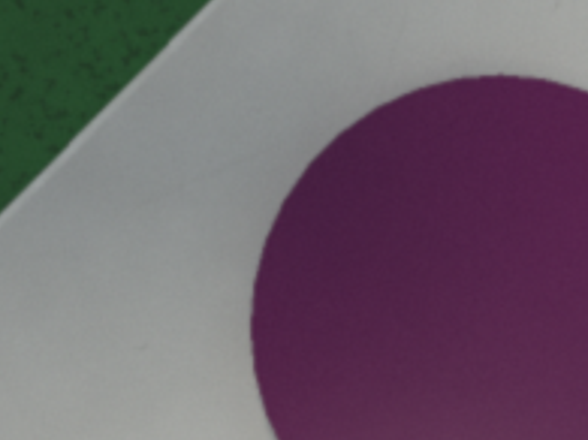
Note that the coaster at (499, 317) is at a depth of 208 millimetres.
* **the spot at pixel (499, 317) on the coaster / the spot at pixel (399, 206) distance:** 28 millimetres
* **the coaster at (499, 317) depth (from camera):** 208 millimetres
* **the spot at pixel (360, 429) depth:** 207 millimetres
